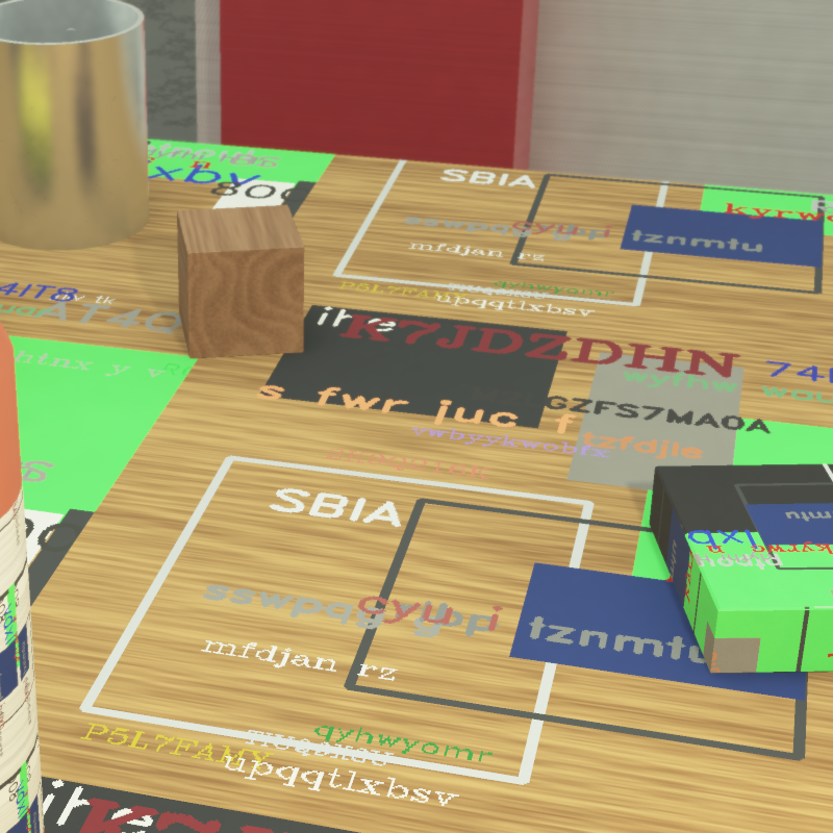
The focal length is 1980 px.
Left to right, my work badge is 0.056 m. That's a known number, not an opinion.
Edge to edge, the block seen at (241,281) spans 0.058 m.
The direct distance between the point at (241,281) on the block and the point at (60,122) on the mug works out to 0.163 m.
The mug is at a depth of 1.006 m.
